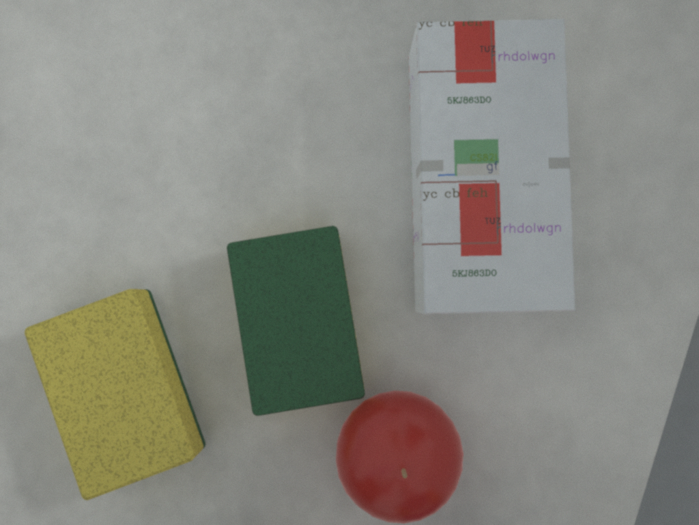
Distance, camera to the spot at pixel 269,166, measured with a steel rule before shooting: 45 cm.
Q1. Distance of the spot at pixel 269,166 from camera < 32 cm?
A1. Nope

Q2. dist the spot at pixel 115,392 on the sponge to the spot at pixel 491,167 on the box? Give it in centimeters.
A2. 26 cm

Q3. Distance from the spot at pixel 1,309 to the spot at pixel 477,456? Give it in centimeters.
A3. 33 cm

